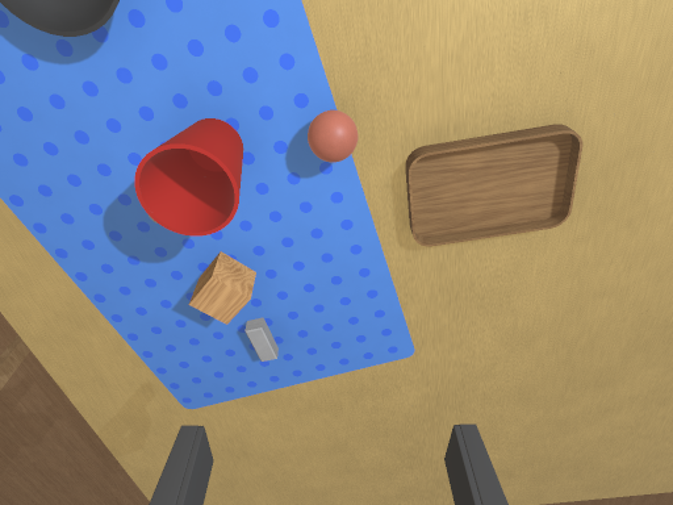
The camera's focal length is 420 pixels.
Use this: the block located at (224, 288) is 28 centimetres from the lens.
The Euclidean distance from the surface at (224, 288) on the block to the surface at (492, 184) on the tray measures 19 centimetres.
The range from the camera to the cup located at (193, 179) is 25 centimetres.
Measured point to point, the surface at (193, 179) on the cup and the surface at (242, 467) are 35 centimetres apart.
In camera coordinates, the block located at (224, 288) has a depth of 28 centimetres.
